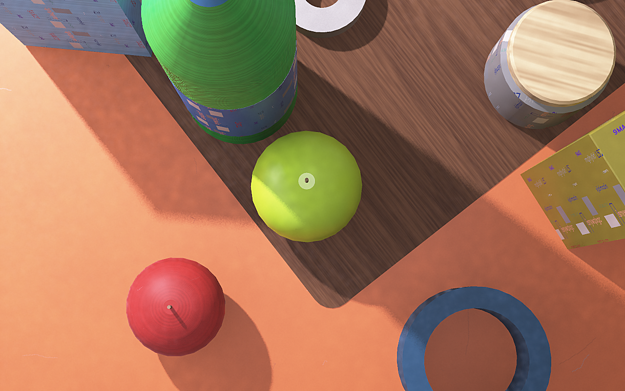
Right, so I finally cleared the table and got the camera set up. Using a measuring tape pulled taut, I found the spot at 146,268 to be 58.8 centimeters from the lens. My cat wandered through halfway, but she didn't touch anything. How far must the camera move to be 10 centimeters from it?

48.8 centimeters

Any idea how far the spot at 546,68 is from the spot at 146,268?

23.2 centimeters

